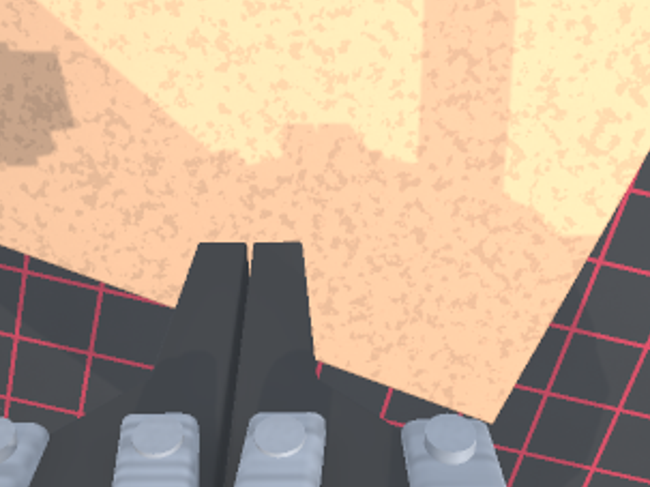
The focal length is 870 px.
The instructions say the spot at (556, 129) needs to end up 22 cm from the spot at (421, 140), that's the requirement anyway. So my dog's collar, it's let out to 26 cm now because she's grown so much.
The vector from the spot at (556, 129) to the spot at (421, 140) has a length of 3 cm.
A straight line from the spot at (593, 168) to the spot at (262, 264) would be 10 cm long.
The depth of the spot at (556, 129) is 18 cm.
